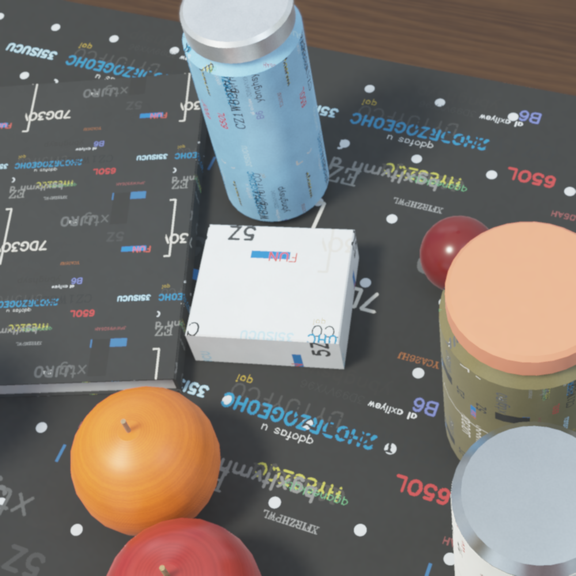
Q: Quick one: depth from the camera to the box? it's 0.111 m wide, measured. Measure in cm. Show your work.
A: Physical size = 11.1 cm (given)
Opposite edges: (195, 290), (352, 299)
Apparent size = sqrt((352 - 195)^2 + (299 - 290)^2) = 157 px
Focal length ≈ 1150 px
Distance = focal length * physical size / apparent size = 1150 * 11.1 / 157 = 81.3 cm
